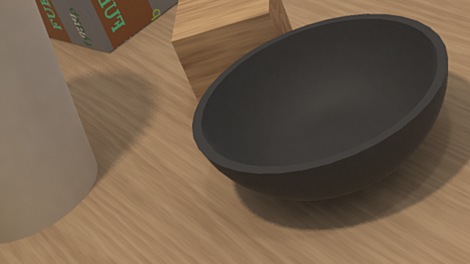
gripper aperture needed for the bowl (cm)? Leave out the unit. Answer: 7.5
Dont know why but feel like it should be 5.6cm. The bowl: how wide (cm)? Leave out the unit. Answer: 7.5
